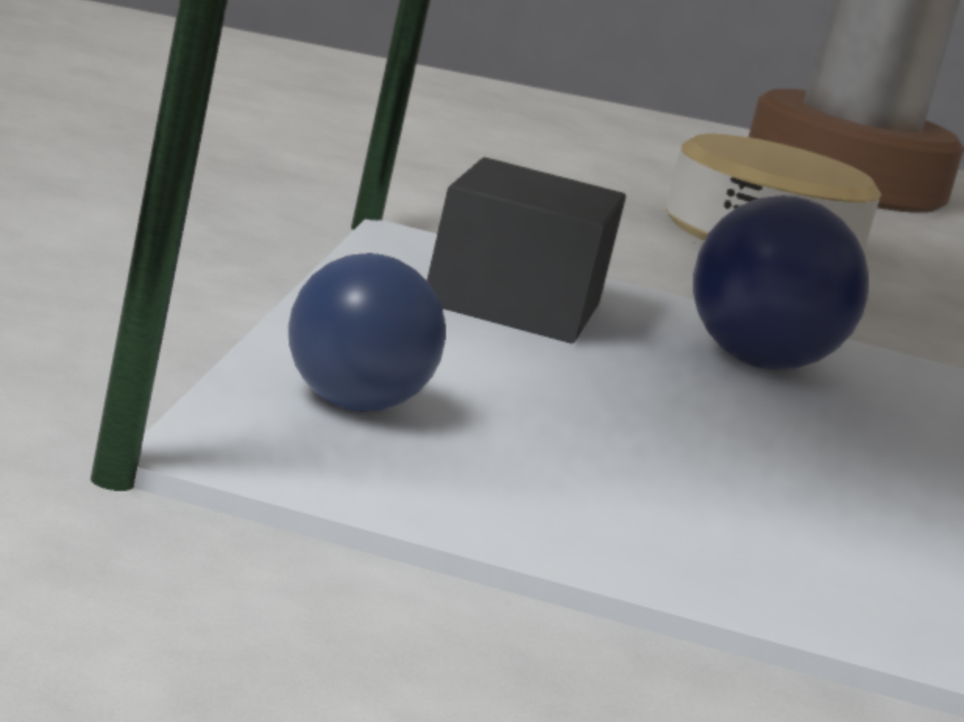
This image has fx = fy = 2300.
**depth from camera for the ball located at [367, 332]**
around 0.6 meters

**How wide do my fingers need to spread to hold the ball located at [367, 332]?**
around 0.042 meters

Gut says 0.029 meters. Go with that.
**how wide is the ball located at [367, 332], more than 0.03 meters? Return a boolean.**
true

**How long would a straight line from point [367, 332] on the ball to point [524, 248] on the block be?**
around 0.141 meters

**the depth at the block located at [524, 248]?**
around 0.728 meters

